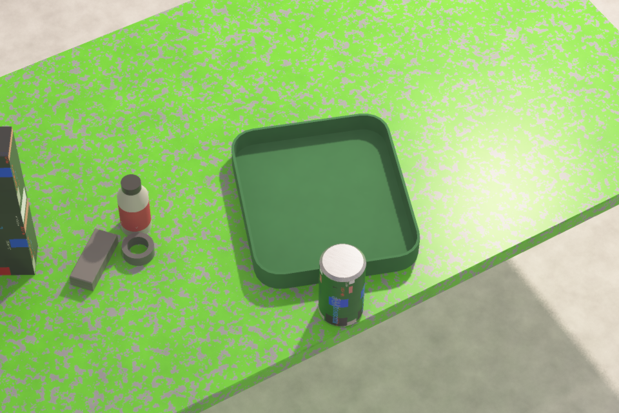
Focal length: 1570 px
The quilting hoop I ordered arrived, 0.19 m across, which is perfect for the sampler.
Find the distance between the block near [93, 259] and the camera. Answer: 2.32 m
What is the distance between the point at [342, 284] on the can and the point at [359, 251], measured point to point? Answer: 0.06 m
